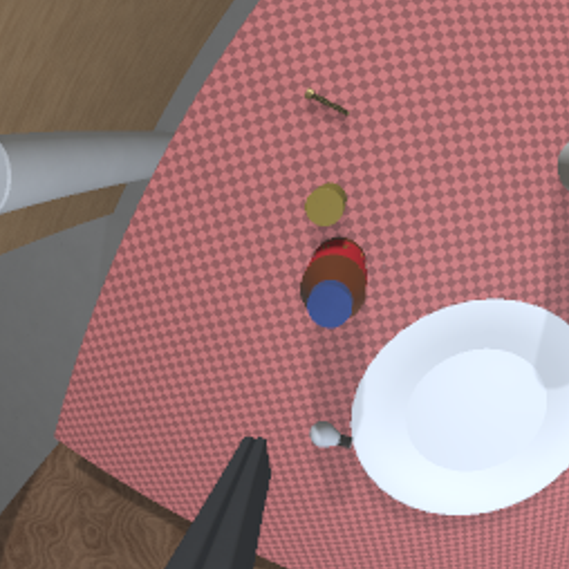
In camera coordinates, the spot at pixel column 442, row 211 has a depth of 38.5 cm.
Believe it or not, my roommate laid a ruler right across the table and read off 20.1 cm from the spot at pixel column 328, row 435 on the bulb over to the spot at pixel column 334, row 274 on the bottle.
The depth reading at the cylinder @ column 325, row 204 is 34.4 cm.
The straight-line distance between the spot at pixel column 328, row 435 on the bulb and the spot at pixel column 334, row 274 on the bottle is 20.1 cm.
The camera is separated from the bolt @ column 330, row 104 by 36.9 cm.
